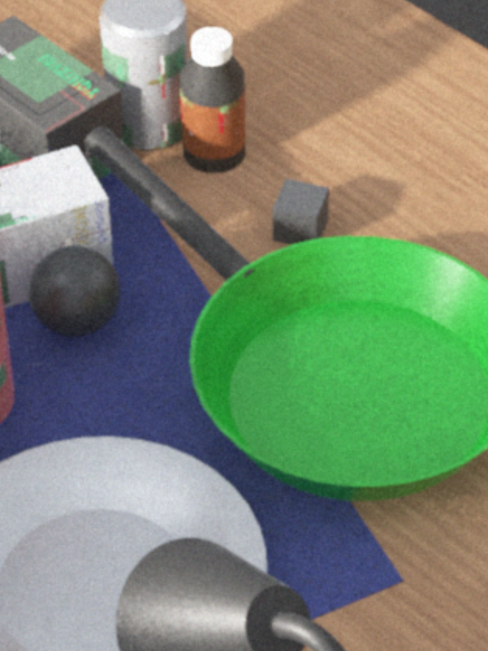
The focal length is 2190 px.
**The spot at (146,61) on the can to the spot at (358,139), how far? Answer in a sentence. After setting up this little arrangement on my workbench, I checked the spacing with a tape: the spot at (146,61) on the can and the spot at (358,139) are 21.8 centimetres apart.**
It's 21.8 centimetres.

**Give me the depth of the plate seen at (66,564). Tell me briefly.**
Depth: 166.4 centimetres.

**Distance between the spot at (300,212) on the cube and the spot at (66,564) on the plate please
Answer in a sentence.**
I get 39.6 centimetres.

